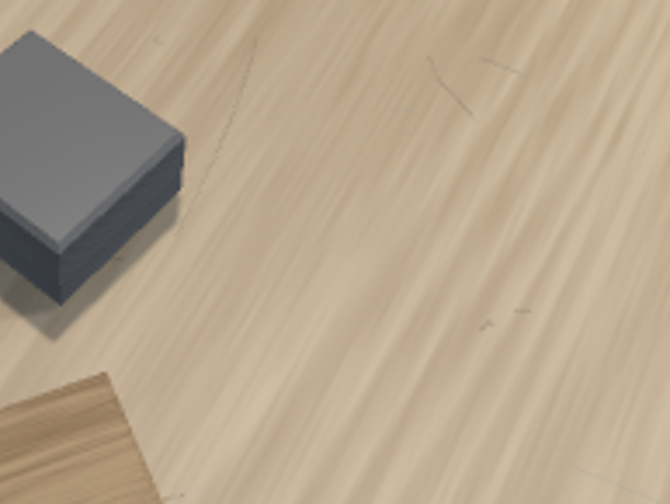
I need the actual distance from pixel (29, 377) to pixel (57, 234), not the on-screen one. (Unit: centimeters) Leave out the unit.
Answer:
2.8
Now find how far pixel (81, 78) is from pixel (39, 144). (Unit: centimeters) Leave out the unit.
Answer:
1.8
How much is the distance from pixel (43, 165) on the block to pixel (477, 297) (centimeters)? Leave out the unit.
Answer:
8.7
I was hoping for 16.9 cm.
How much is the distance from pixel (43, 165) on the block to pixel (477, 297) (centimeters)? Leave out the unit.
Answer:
8.7
